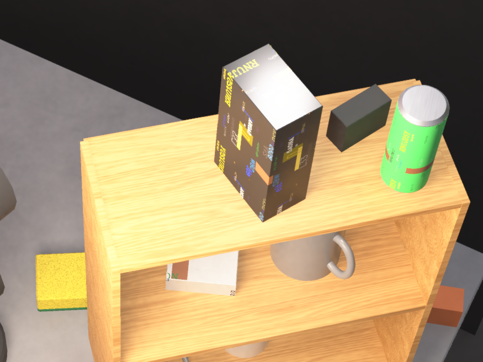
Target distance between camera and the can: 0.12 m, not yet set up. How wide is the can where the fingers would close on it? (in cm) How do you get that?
Distance from the camera ≈ 155.1 cm
Opposite edges: (390, 131), (438, 146)
Size in the image = √((438 - 390)² + (146 - 131)²) = 50 px
Focal length ≈ 1490 px
Actual size = distance from the camera · size in the image / focal length = 155.1 · 50 / 1490 = 5.2 cm
